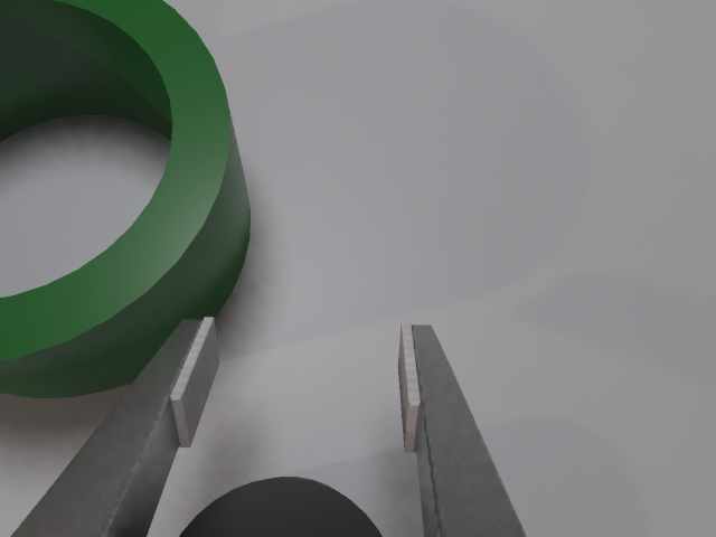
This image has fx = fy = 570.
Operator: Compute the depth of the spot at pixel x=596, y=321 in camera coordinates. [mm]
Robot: 171 mm.
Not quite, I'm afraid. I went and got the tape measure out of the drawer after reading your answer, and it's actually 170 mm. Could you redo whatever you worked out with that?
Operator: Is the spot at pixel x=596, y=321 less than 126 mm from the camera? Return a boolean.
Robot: False
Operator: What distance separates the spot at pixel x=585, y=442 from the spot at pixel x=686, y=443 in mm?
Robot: 29 mm.
